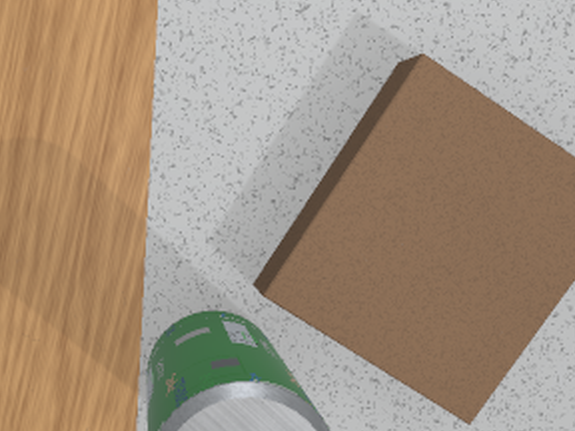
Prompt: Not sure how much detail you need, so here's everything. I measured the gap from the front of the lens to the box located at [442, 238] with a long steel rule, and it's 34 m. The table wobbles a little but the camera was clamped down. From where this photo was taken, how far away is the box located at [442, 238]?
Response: 34 m can't be right. It looks like about 33.6 centimeters.

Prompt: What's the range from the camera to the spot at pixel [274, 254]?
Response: 34.9 centimeters

